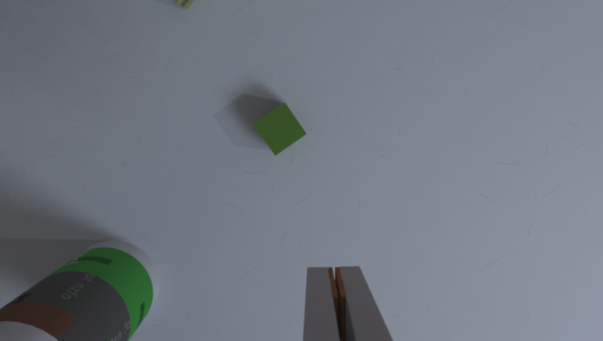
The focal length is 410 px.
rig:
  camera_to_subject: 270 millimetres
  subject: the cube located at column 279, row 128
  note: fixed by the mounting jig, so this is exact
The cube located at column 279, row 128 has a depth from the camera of 270 millimetres.
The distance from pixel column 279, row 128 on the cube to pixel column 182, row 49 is 90 millimetres.
